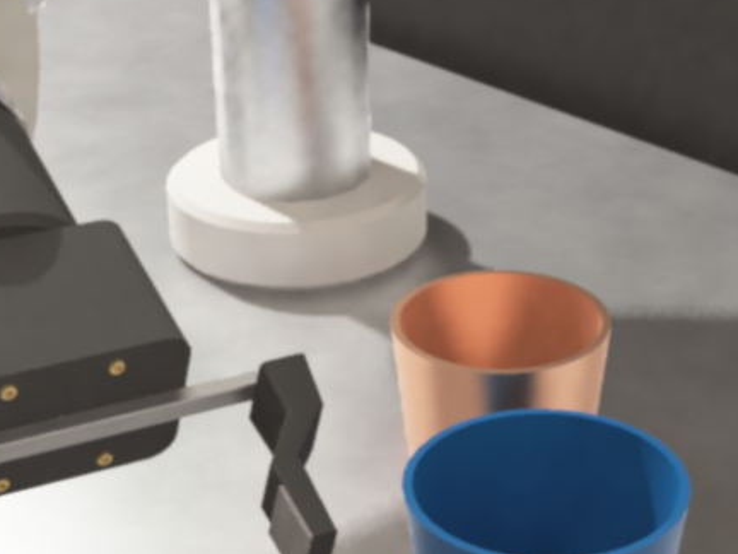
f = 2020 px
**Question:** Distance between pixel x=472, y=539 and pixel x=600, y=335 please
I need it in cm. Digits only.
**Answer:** 8.3

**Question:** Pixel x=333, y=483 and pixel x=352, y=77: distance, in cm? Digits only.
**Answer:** 22.2

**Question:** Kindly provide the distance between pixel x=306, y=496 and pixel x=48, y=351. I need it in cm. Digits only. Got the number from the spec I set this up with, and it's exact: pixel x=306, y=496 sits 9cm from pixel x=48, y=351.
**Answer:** 9

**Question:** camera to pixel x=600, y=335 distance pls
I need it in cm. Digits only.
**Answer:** 70

